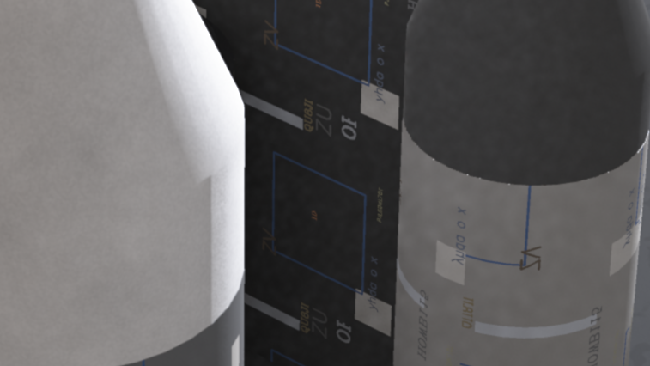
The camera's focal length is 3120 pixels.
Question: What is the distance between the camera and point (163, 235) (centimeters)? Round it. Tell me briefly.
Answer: 60 centimeters, roughly.

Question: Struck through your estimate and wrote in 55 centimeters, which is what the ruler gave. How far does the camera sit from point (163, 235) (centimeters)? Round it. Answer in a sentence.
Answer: The answer is 55 centimeters.

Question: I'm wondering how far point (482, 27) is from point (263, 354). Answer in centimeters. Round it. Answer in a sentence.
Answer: It comes to 16 centimeters.

